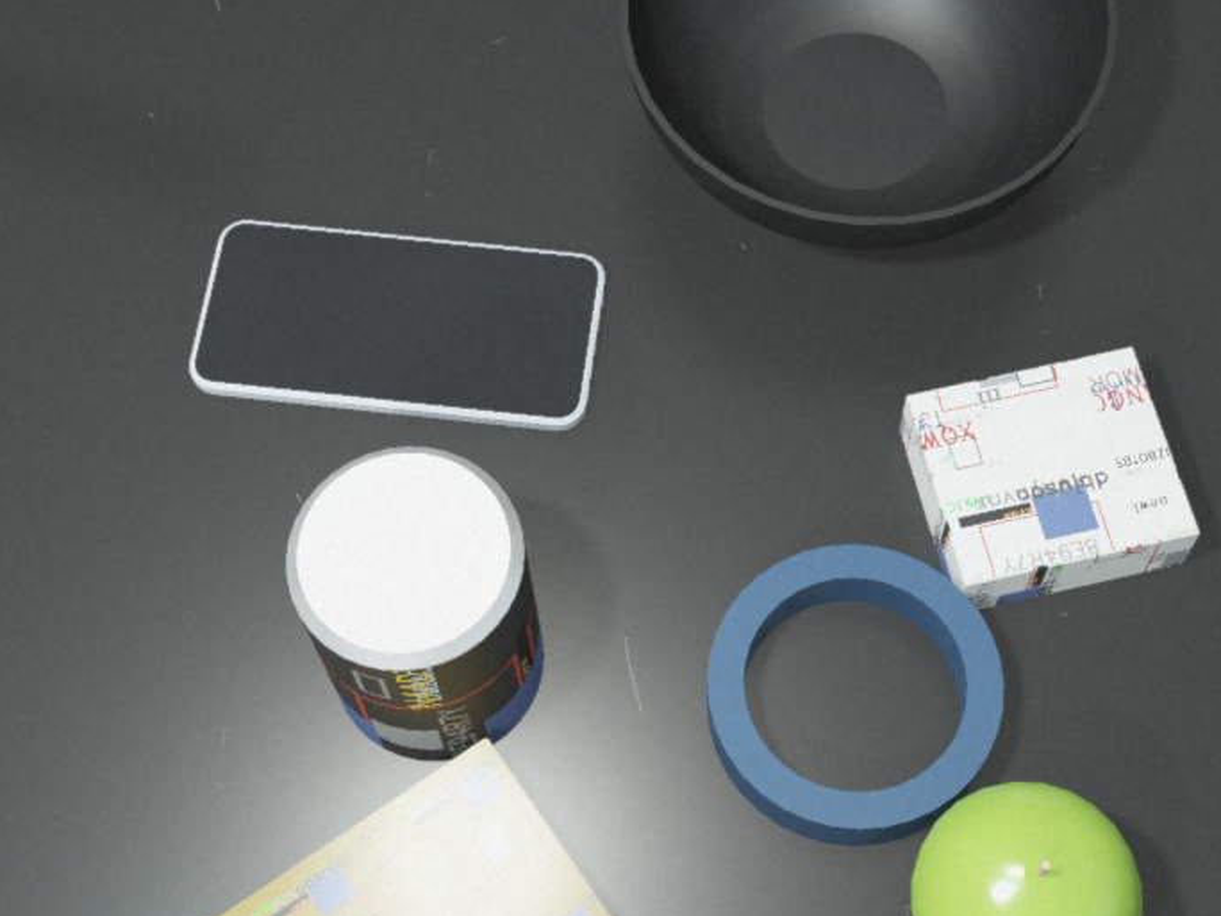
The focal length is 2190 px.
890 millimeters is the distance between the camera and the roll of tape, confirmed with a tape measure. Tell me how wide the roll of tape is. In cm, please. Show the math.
Depth = 89.0 cm (from the question)
Opposite edges: (707, 695), (1002, 695)
Span in the image = 1002 − 707 = 295 px
Physical span = depth × span in the image ÷ focal length = 89.0 × 295 ÷ 2190 = 12.0 cm
